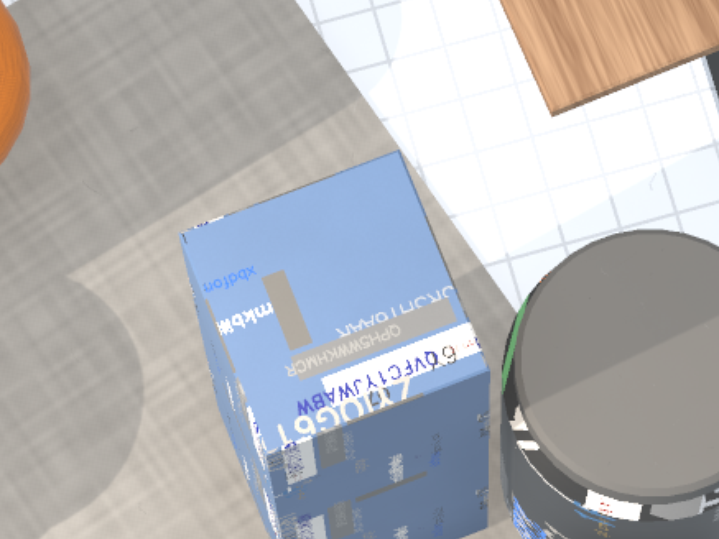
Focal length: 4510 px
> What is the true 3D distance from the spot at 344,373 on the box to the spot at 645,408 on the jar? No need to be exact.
About 0.1 meters
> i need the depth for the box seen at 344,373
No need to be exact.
About 1.3 meters
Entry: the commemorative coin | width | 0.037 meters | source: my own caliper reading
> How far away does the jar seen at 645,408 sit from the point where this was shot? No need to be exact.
About 1.3 meters
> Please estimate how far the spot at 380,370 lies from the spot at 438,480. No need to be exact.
About 0.1 meters
